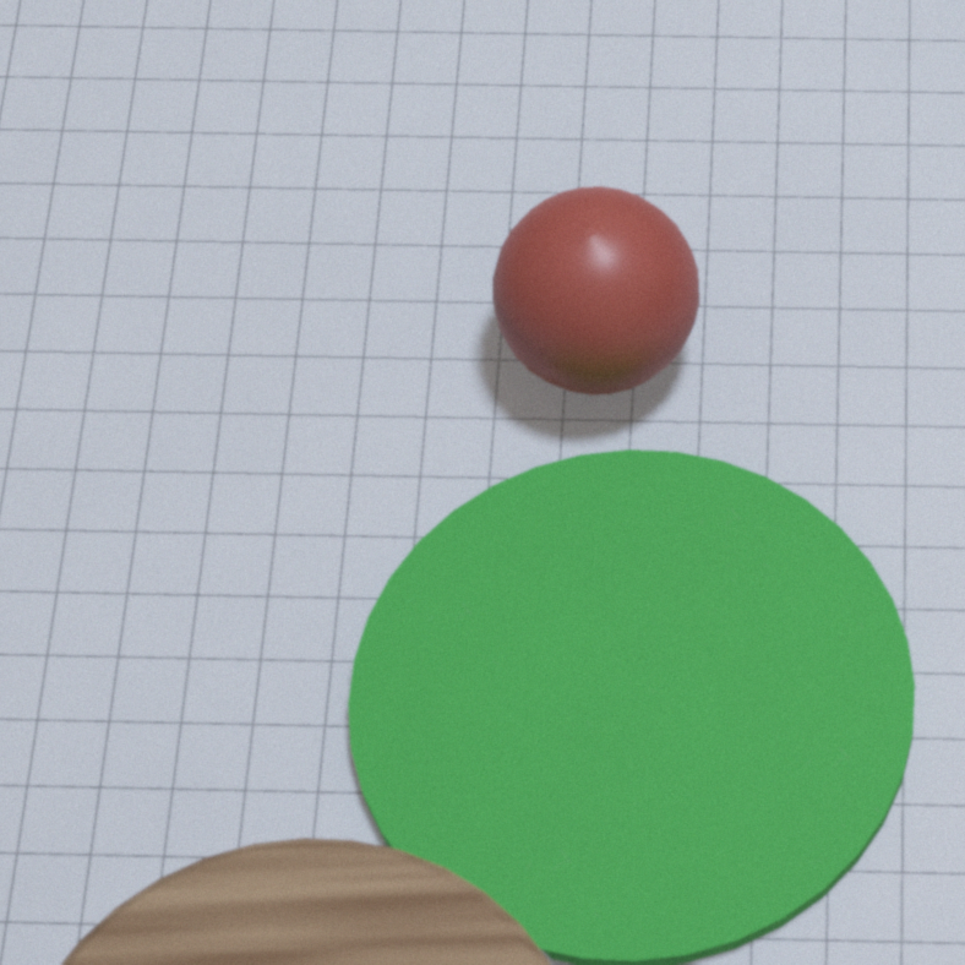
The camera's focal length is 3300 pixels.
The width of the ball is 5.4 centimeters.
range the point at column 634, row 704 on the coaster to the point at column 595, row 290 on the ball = 10.7 centimeters
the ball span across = 5.4 centimeters
